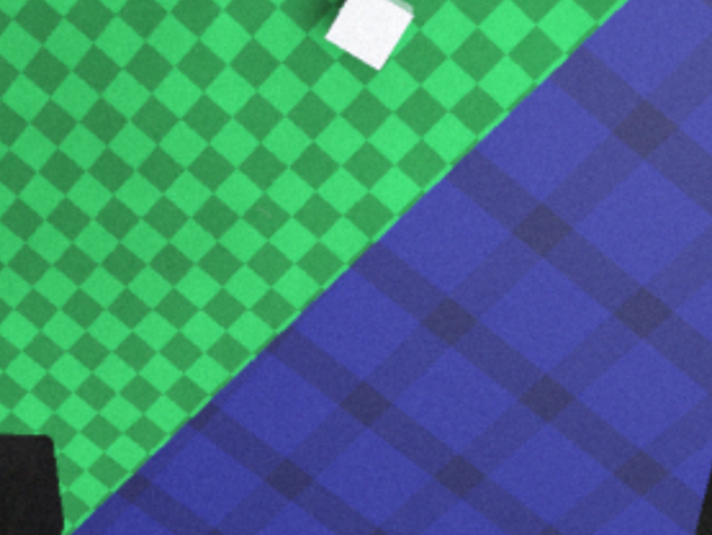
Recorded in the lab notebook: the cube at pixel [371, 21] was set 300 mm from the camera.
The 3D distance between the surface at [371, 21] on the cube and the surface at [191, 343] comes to 156 mm.
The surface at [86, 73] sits 333 mm from the camera.
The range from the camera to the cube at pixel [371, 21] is 300 mm.
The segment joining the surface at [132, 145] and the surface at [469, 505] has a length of 207 mm.
